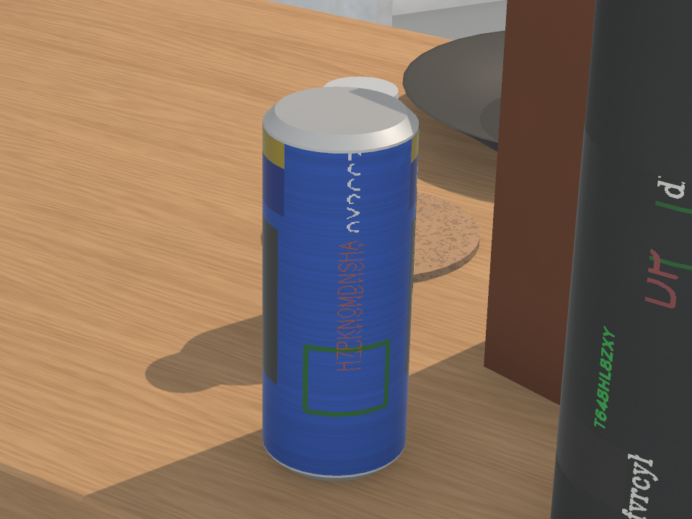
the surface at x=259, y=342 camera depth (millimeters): 714
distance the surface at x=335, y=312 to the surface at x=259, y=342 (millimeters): 132
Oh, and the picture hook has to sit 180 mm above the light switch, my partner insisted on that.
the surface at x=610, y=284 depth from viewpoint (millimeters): 511
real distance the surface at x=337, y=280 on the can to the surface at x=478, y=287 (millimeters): 191
